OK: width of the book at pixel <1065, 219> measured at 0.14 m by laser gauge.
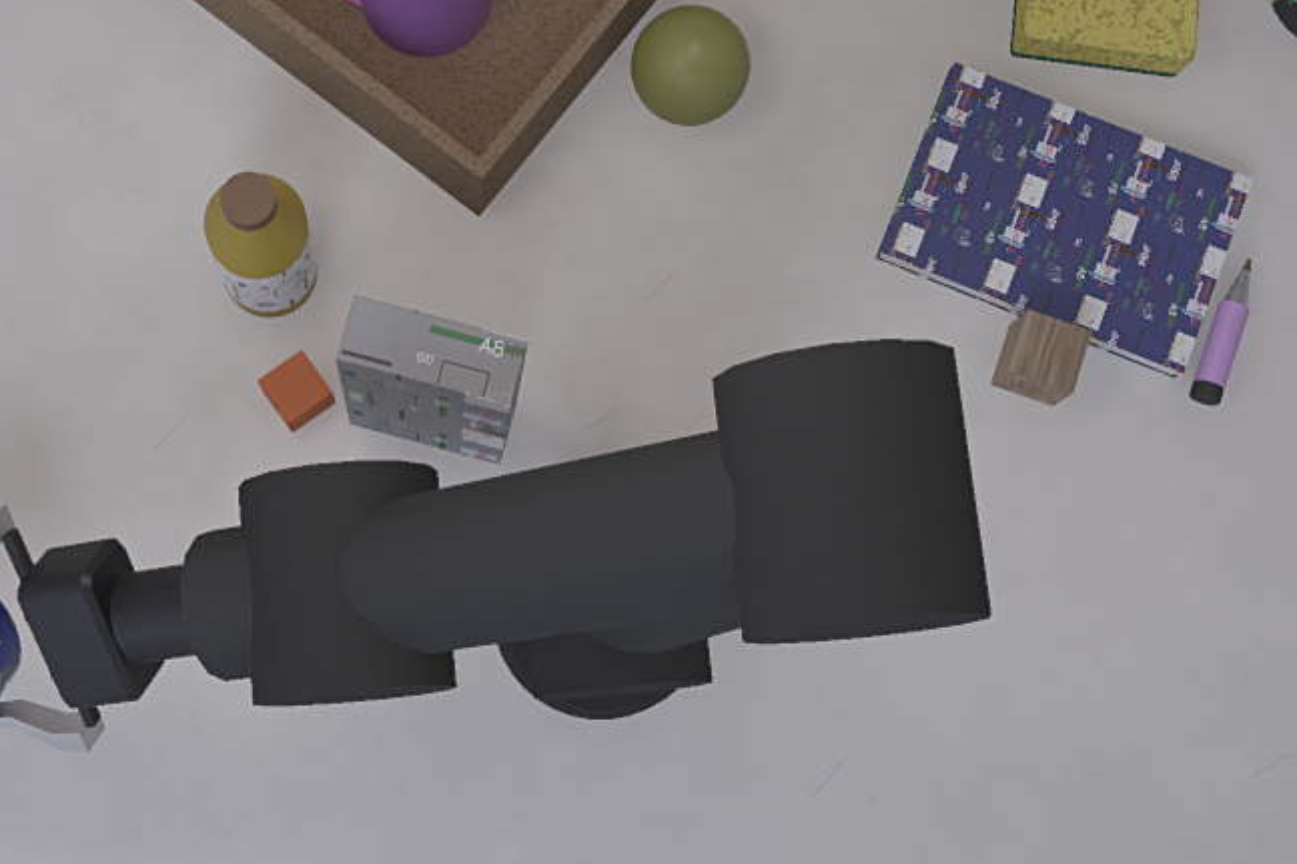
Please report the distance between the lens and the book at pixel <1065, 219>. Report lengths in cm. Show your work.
True span: about 14.0 cm (your figure)
Edge pixels: (1031, 309), (1105, 121)
Span in pixels = sqrt((1105 - 1031)^2 + (309 - 121)^2) = 202 px
Focal length: about 1980 px
Distance = focal length * true span / span in pixels = 1980 * 14.0 / 202 = 137.2 cm
